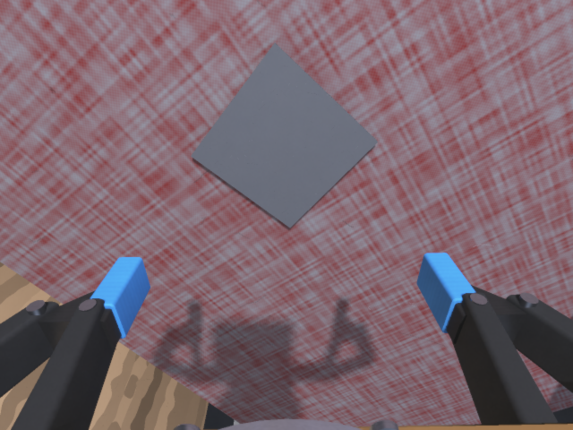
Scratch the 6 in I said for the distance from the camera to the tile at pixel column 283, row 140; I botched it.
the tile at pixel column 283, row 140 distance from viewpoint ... 8 in.
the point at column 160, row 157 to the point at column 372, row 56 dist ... 5 in.
